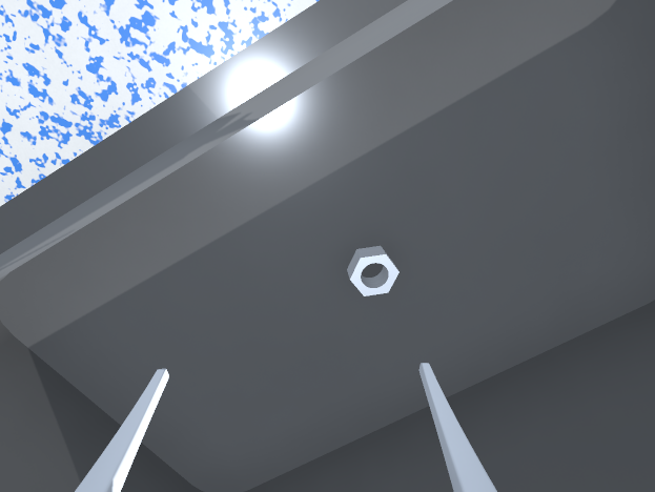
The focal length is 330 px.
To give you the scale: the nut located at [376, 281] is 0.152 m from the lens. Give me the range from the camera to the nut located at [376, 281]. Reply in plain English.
That's 0.152 m.
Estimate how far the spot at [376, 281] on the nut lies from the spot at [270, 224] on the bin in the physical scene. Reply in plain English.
It comes to 0.055 m.
